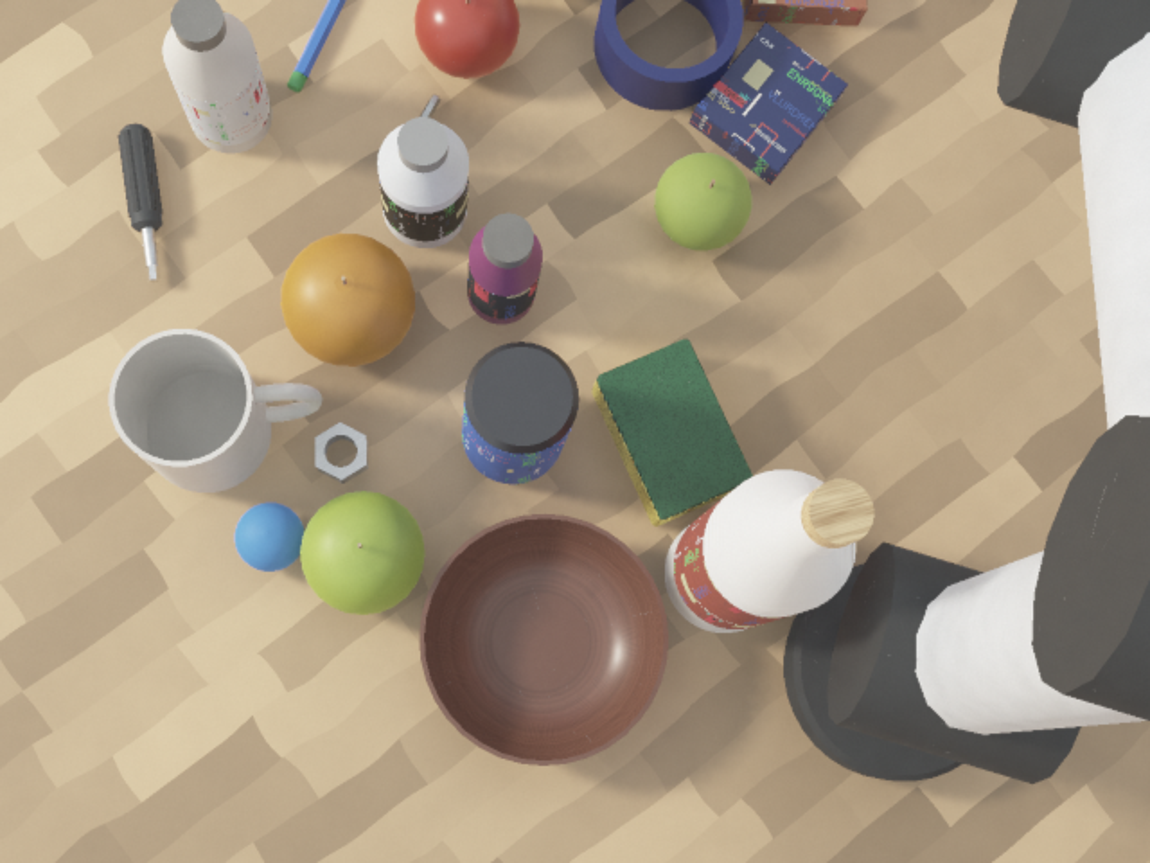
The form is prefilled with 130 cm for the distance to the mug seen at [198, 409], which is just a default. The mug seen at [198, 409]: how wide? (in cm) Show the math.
Distance ≈ 91.1 cm
Opposite edges: (118, 370), (266, 447)
Span in pixels = √((266 − 118)² + (447 − 370)²) = 167 px
Focal length ≈ 1520 px
Actual span = distance × span in pixels ÷ focal length = 91.1 × 167 ÷ 1520 = 10.0 cm
